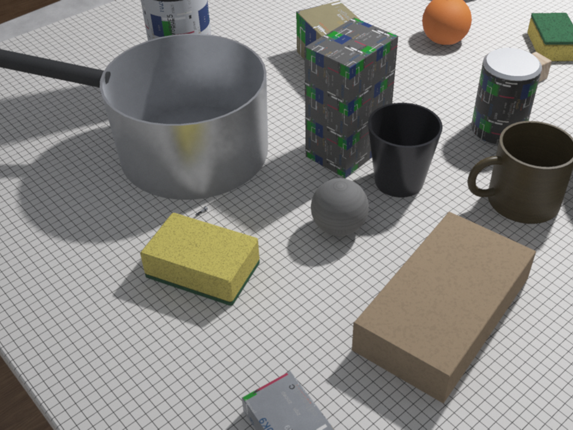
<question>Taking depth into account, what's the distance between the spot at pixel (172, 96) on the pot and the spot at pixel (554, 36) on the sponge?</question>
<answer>58.3 centimetres</answer>
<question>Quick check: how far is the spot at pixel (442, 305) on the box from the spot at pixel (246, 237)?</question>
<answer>22.5 centimetres</answer>
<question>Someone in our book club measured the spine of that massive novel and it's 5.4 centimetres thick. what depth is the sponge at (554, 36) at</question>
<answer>109.7 centimetres</answer>
